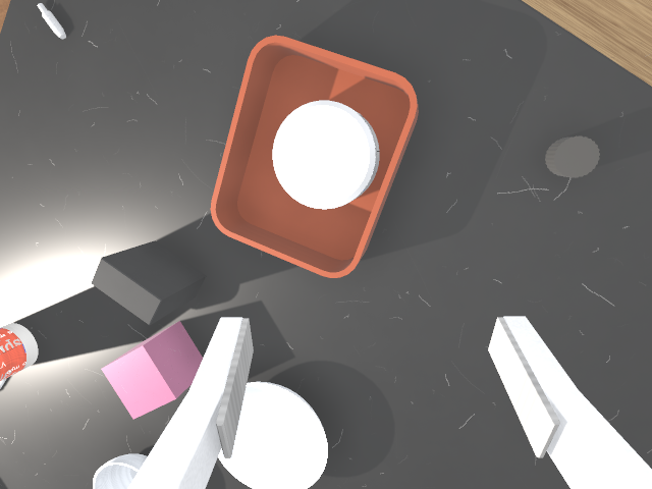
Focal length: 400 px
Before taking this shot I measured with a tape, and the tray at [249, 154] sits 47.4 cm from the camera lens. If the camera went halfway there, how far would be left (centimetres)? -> 23.7
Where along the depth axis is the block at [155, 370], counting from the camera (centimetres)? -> 48.7
